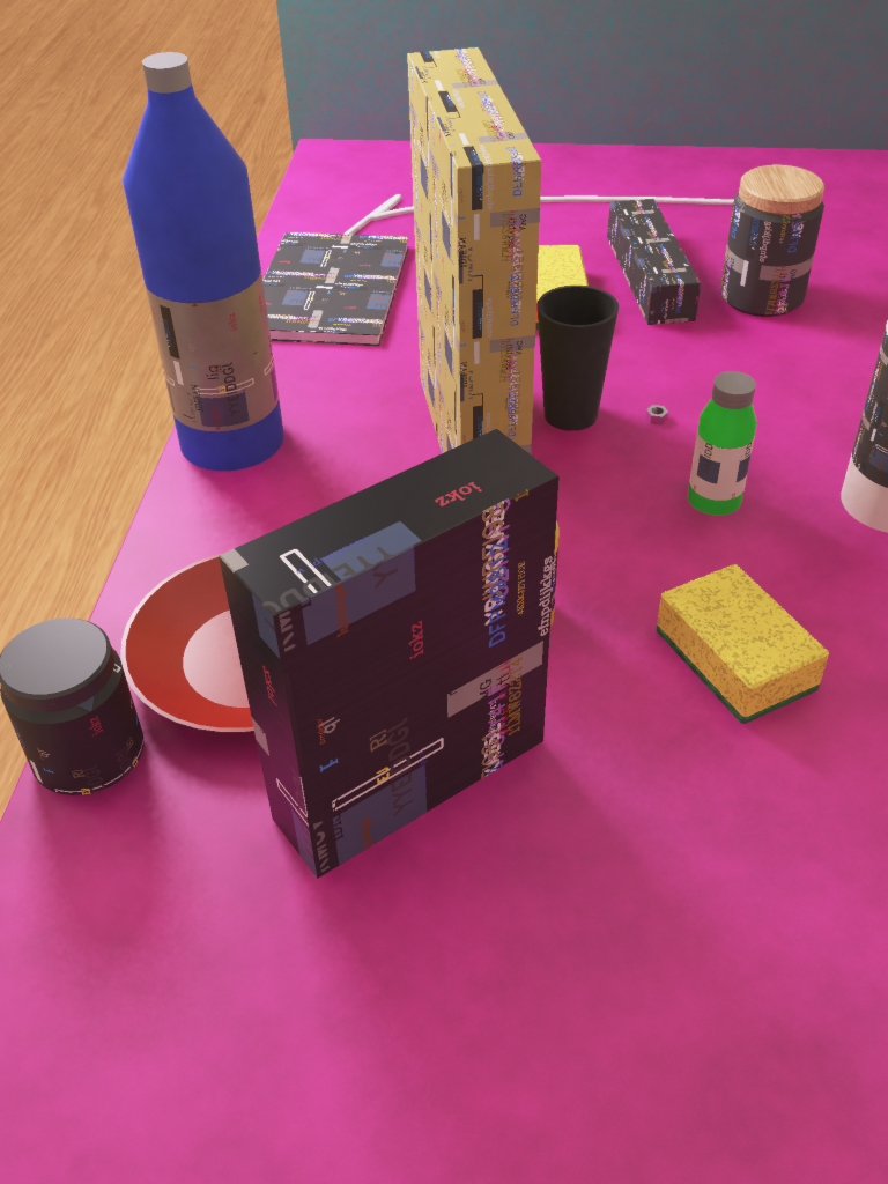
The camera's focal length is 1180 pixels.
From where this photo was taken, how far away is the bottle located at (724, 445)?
~873 mm
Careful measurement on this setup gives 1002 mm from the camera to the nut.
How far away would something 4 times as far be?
4008 mm
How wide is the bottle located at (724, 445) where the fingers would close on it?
~41 mm
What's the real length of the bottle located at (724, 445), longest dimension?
~113 mm
